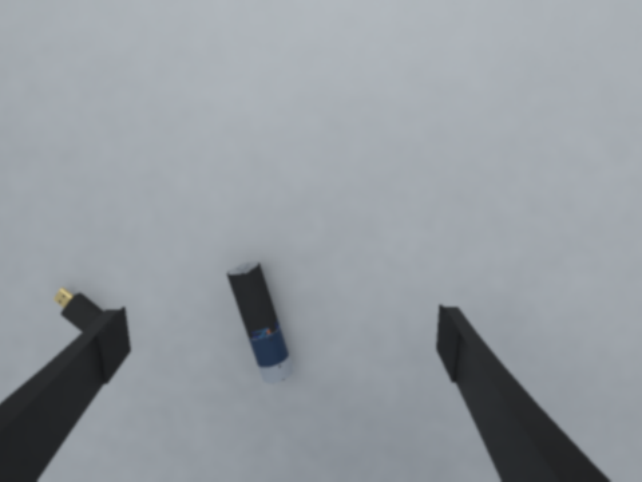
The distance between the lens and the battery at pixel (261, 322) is 19.5 cm.
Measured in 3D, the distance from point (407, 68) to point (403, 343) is 10.9 cm.
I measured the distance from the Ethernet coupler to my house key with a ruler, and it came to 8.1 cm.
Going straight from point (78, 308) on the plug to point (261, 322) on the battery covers 8.7 cm.
